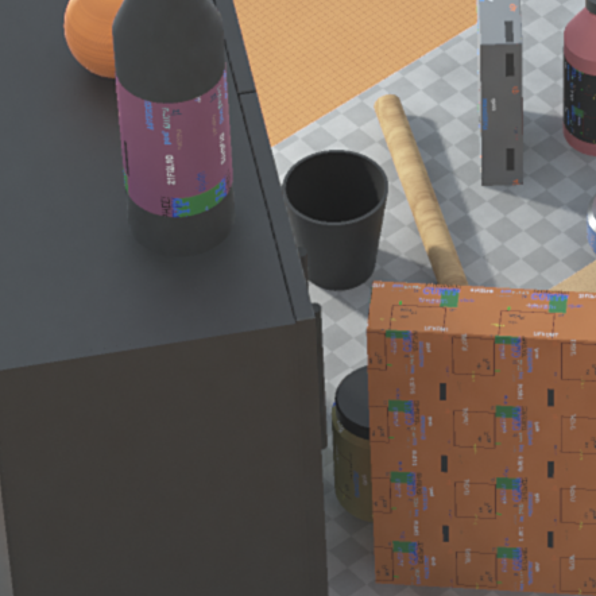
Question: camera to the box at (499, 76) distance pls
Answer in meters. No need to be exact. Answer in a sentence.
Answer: In camera coordinates, the box at (499, 76) has a depth of 4.2 m.

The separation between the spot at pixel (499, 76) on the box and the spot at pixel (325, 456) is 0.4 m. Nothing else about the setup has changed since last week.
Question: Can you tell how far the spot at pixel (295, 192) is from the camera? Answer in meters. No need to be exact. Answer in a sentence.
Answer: The depth at the spot at pixel (295, 192) is 4.5 m.

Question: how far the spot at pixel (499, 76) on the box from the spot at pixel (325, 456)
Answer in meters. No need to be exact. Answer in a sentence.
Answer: Taking depth into account, the spot at pixel (499, 76) on the box and the spot at pixel (325, 456) are 0.4 m apart.

